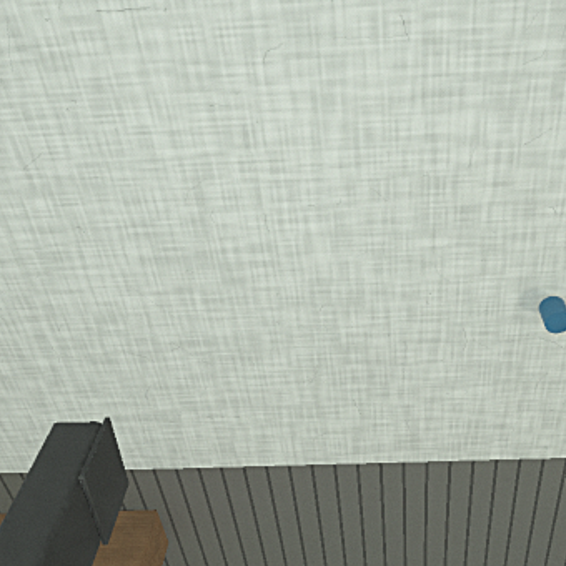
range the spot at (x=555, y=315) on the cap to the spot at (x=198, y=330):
233 millimeters
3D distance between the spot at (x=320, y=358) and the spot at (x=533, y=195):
179 millimeters
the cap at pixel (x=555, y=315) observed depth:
381 millimeters
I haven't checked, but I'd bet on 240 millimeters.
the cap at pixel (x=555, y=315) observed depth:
381 millimeters
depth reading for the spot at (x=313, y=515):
1565 millimeters
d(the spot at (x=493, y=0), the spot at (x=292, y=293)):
205 millimeters
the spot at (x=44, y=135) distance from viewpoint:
372 millimeters
